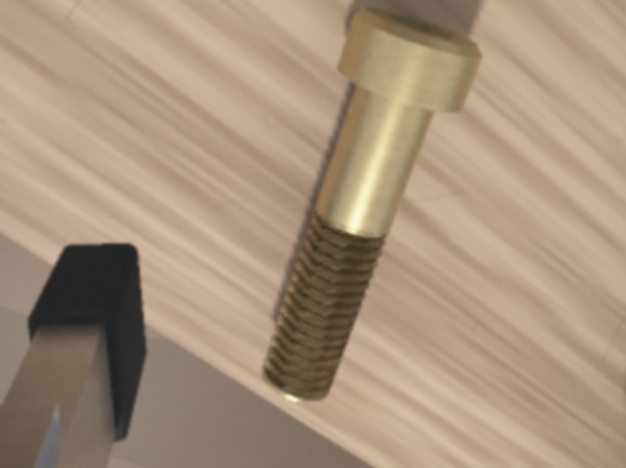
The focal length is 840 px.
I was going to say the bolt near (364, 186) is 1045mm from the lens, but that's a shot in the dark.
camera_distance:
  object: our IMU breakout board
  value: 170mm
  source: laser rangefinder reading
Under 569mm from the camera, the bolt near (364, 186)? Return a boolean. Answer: true
